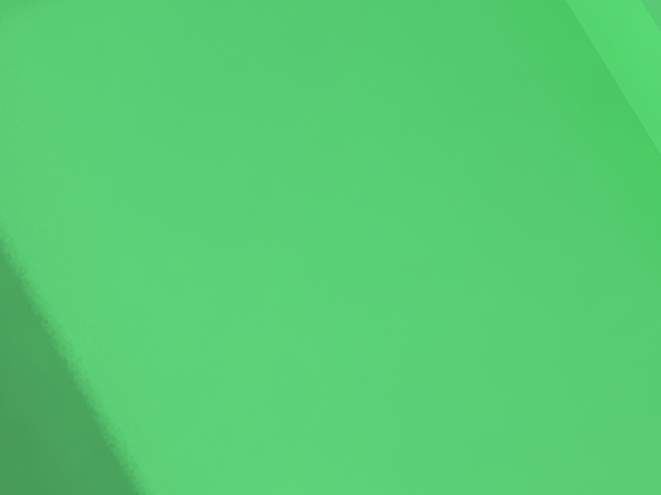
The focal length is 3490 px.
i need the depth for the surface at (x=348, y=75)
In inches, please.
29

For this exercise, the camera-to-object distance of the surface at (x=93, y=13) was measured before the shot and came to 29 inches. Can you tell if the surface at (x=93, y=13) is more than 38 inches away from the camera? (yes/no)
no

